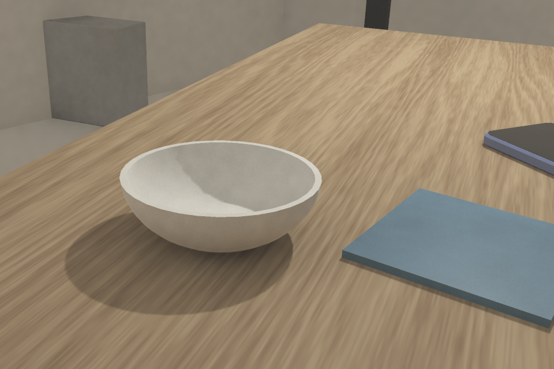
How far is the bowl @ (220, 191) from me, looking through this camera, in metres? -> 0.336
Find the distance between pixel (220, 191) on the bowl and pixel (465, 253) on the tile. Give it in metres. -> 0.124
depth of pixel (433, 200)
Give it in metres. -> 0.346
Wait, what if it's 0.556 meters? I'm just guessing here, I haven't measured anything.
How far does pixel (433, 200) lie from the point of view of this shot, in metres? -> 0.346
